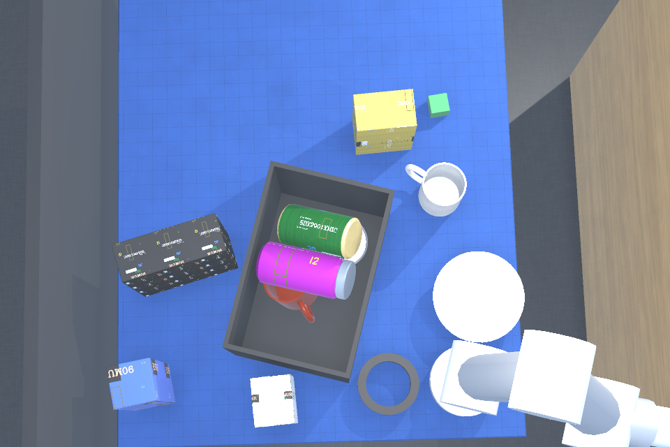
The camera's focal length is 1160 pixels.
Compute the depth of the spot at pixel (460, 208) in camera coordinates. 2.02m
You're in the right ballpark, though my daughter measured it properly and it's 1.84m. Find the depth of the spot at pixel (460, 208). 1.84m
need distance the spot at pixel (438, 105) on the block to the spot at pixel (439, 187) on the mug 0.13m
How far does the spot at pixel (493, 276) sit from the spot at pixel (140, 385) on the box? 0.58m
